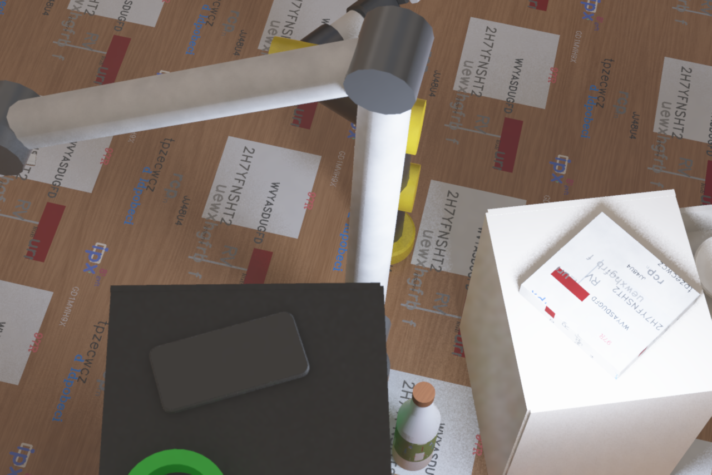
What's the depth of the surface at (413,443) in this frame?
1.88 metres
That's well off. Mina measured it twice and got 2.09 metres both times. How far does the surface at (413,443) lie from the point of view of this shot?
2.09 metres
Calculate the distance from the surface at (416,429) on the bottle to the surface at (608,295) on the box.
0.37 metres
